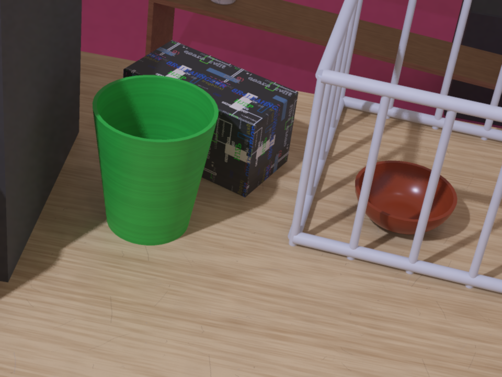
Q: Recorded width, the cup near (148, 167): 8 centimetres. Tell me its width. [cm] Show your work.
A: Real size ≈ 8.0 cm (your figure)
Answer: 8.0 cm
